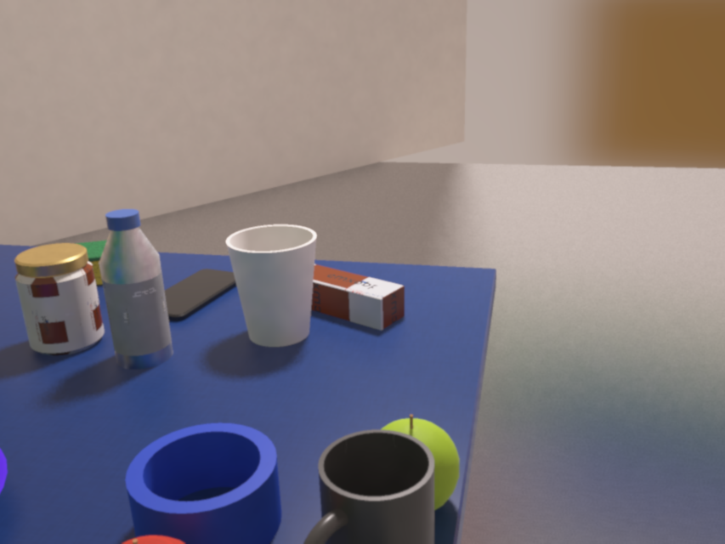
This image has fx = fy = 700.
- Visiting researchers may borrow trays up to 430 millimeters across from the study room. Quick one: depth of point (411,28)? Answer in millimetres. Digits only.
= 4976
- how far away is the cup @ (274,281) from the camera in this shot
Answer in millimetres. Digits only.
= 696
